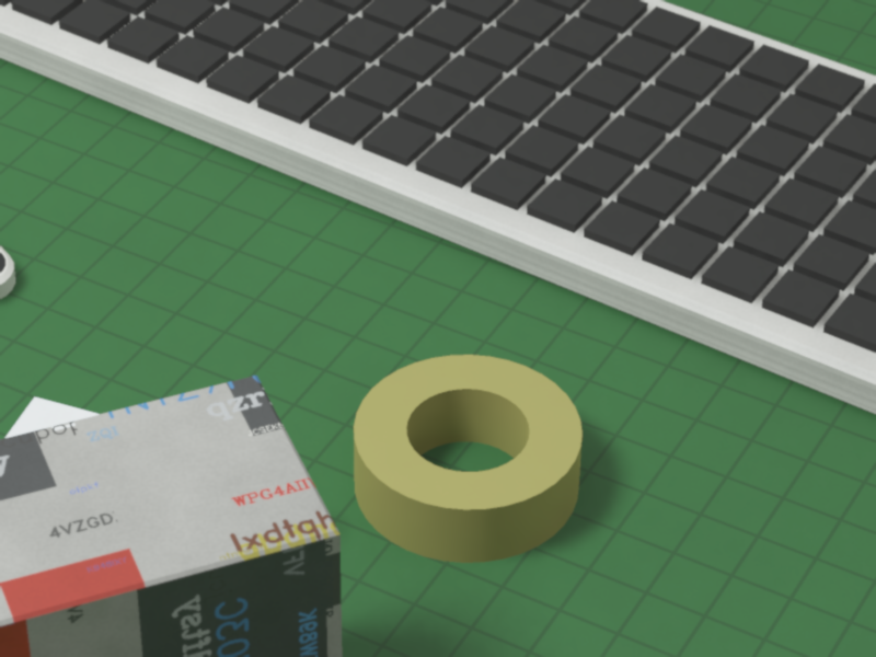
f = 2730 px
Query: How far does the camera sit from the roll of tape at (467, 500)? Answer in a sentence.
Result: It's roughly 68.9 centimeters from the lens.
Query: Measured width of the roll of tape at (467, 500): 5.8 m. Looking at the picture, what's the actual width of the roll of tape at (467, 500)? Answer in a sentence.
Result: Roughly 5.8 centimeters. The 5.8 m figure must have the wrong number or unit.
